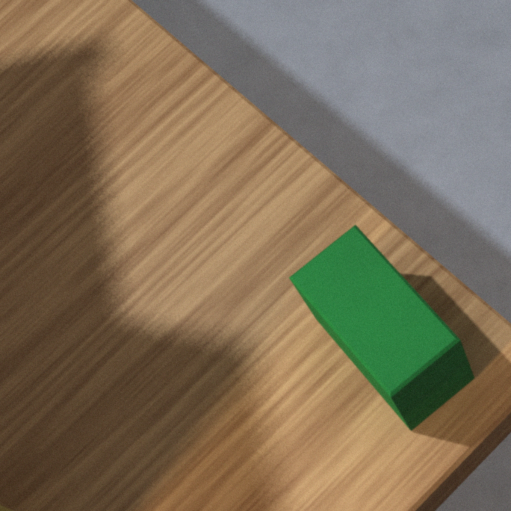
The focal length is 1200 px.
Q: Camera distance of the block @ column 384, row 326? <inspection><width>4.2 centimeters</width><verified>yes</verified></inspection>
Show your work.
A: Actual span = 4.2 cm (as stated)
Edge pixels: (348, 356), (419, 295)
Span in the image = sqrt((419 - 348)^2 + (356 - 295)^2) = 94 px
Depth = focal length * actual span / span in the image = 1200 * 4.2 / 94 = 53.6 cm
